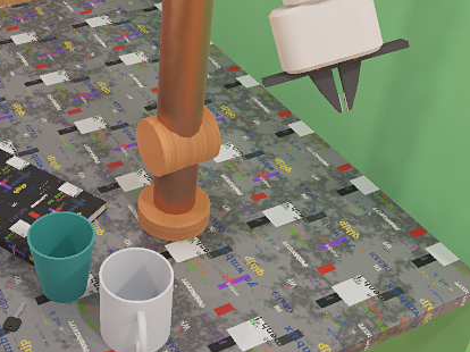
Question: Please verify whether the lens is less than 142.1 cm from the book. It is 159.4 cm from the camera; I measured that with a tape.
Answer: No.

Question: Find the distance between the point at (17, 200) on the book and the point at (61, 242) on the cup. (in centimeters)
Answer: 20.2 cm.

